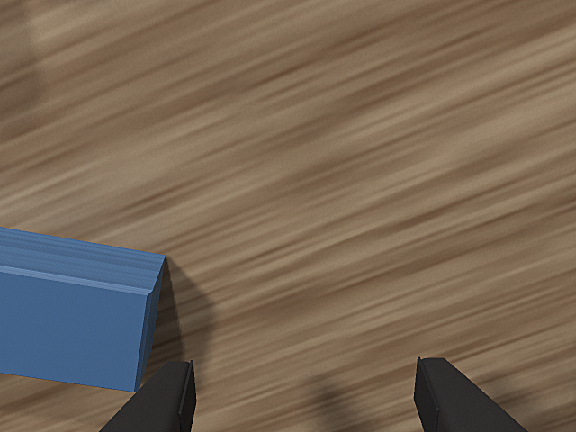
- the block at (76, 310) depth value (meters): 0.19
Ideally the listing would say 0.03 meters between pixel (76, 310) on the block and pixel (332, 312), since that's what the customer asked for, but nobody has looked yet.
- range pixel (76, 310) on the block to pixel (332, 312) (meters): 0.1
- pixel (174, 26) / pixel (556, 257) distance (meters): 0.17
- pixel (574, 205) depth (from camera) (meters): 0.22
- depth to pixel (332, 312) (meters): 0.23
